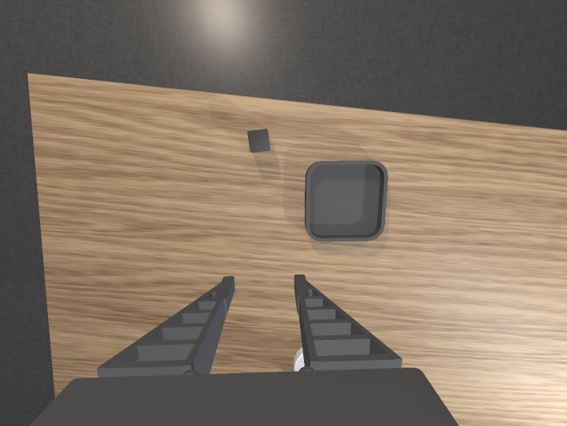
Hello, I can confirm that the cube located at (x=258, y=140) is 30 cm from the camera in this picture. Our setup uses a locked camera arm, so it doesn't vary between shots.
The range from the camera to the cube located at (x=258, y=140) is 30 cm.
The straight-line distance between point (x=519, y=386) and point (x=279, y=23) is 97 cm.
